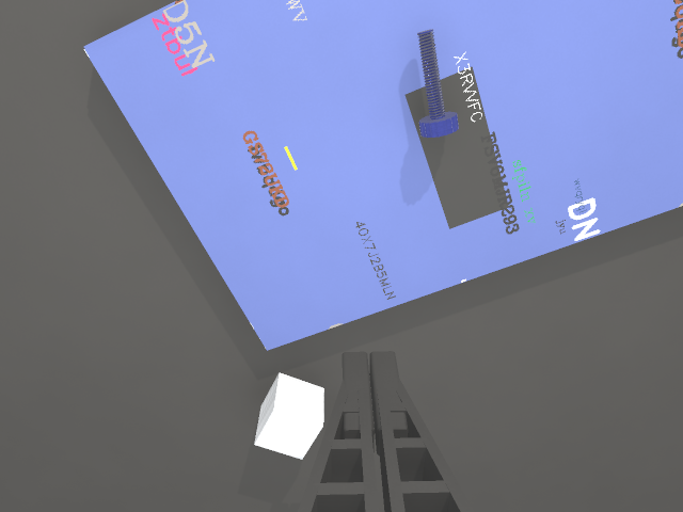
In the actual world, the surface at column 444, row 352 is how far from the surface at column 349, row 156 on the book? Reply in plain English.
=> It's about 4.9 inches.
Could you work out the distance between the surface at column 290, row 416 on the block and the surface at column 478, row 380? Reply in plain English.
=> Close to 4.2 inches.
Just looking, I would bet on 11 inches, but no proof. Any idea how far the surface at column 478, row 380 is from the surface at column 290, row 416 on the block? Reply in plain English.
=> They're about 4.2 inches apart.
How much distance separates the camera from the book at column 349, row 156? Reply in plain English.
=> Roughly 7.6 inches.
